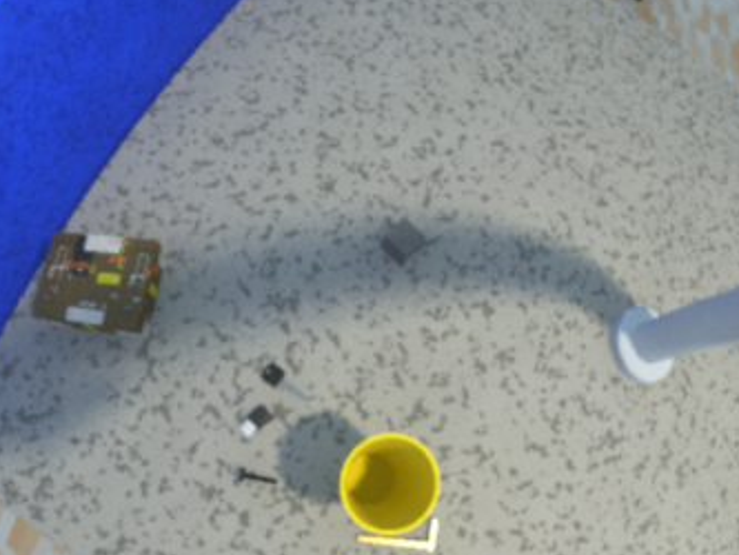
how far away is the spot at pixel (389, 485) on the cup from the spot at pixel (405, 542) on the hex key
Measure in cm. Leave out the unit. 6
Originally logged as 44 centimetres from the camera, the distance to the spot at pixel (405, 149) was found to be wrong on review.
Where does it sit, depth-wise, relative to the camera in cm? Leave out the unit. 62.2
